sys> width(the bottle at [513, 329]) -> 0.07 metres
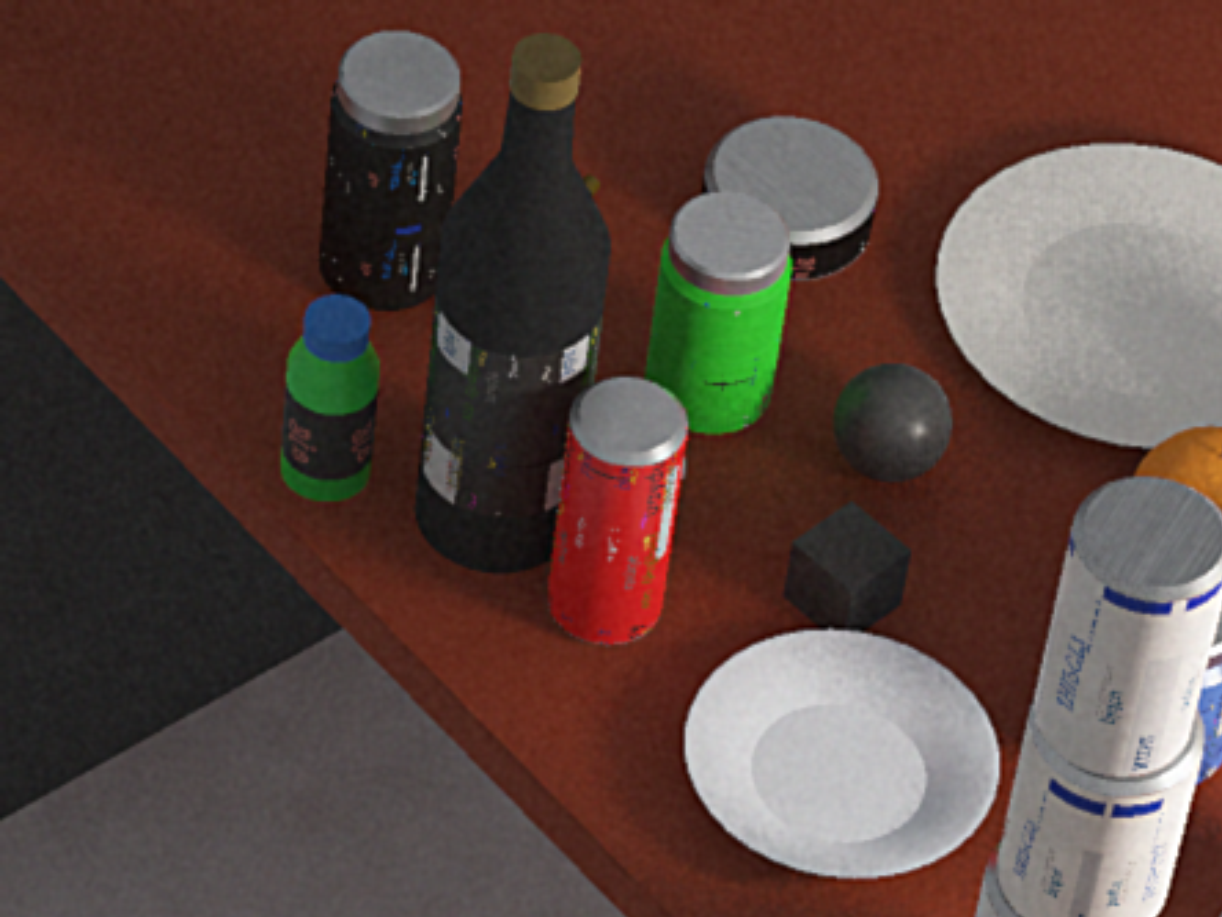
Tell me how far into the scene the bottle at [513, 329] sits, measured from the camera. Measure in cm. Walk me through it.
True size = 7.0 cm (from the question)
Edges: (435, 294), (602, 311)
Size in the image = √((602 - 435)² + (311 - 294)²) = 168 px
Focal length ≈ 6370 px
Depth = focal length · true size / size in the image = 6370 · 7.0 / 168 = 265.4 cm
